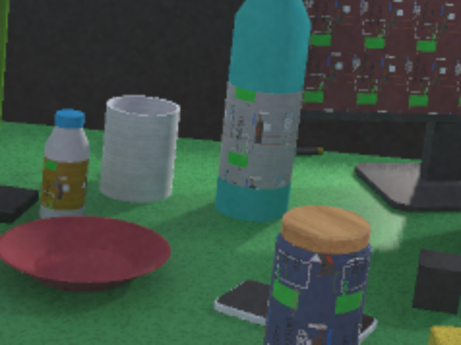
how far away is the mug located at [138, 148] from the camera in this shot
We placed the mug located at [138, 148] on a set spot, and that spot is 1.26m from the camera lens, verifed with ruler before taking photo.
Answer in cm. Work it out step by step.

Distance from the camera ≈ 126.0 cm (given)
Answer: 126.0 cm
